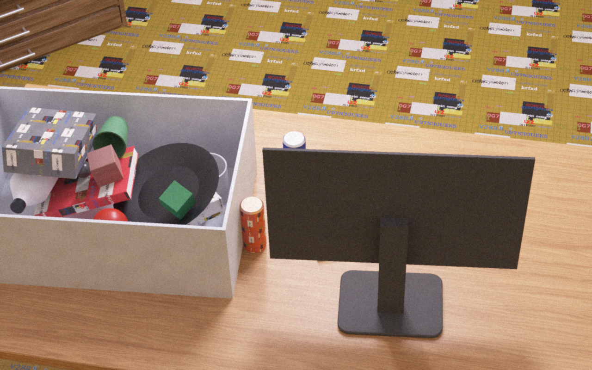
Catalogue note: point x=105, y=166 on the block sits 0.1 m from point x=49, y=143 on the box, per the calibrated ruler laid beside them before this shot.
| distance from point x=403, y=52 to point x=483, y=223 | 1.45 m |
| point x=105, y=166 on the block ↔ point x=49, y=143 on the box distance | 0.1 m |
